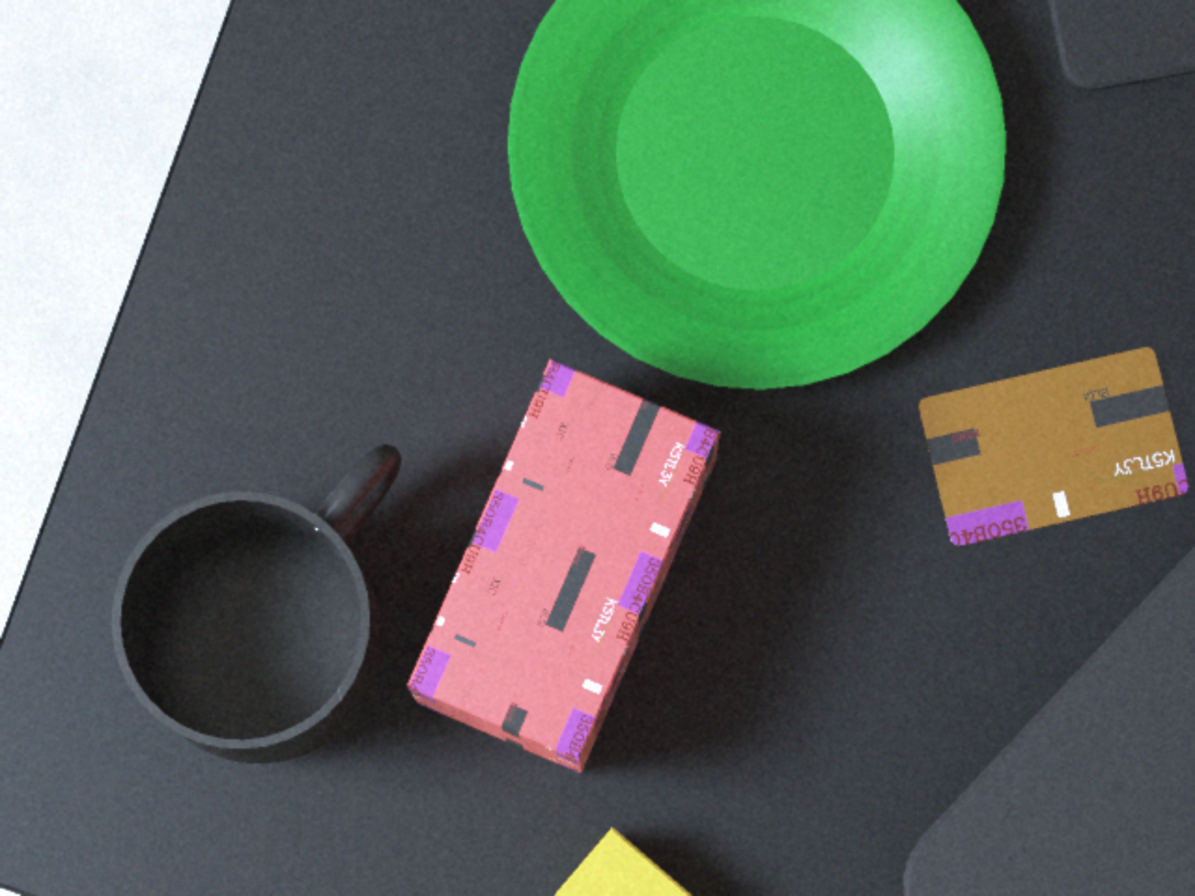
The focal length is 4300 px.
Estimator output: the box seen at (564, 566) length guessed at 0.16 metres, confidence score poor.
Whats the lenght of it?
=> close to 0.13 metres
